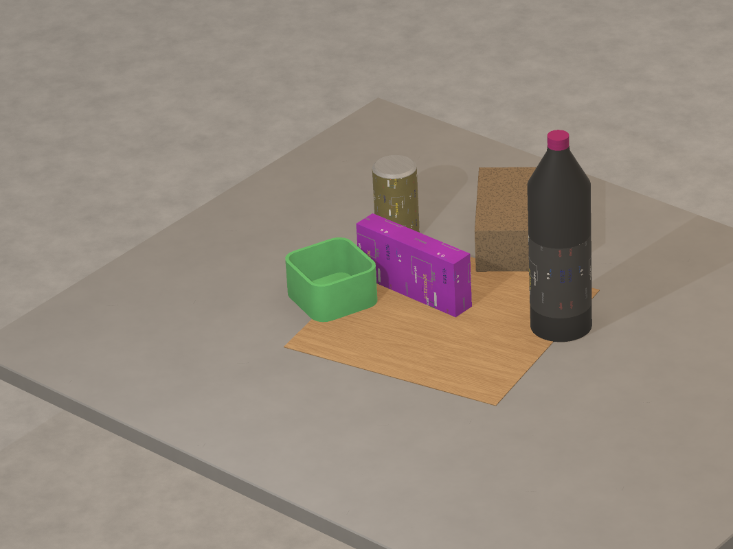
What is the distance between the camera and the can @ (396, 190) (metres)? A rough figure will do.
around 4.5 m

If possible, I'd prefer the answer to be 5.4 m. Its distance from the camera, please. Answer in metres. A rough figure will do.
around 4.5 m

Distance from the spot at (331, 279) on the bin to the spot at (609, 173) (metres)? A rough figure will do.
around 1.7 m

